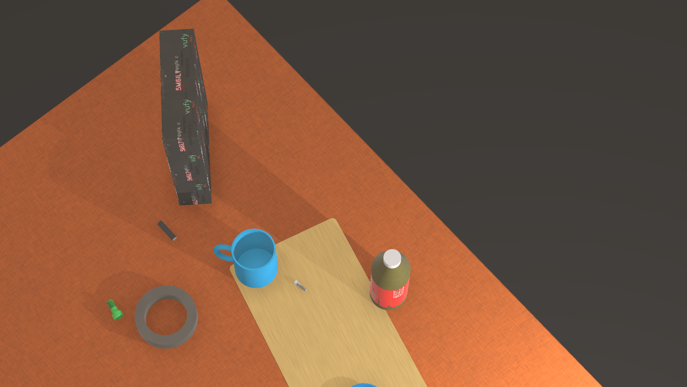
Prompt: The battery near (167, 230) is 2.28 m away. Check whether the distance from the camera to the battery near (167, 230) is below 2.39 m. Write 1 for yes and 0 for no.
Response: 1

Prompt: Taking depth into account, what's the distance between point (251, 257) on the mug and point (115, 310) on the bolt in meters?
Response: It comes to 0.24 m.

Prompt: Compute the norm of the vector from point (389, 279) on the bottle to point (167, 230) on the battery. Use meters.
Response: It comes to 0.4 m.

